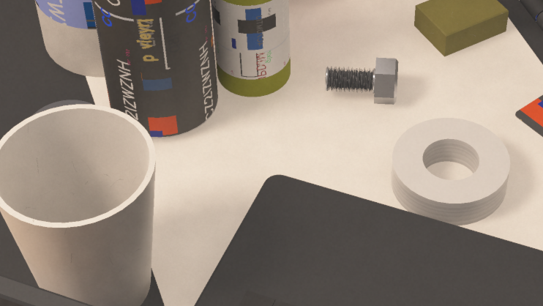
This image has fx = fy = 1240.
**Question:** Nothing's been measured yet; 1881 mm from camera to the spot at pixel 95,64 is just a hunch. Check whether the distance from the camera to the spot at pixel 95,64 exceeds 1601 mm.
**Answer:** No.

